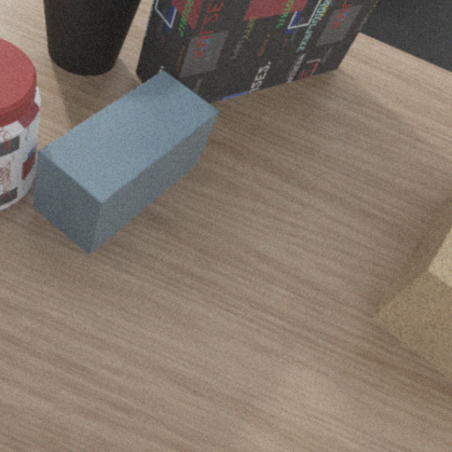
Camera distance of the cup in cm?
~43.2 centimeters
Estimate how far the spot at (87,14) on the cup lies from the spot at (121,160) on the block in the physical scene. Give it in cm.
~13.6 centimeters
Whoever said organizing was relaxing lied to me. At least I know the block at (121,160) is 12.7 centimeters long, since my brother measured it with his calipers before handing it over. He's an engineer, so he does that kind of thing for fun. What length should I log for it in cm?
12.7 centimeters
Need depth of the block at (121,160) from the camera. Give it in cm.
~33.8 centimeters
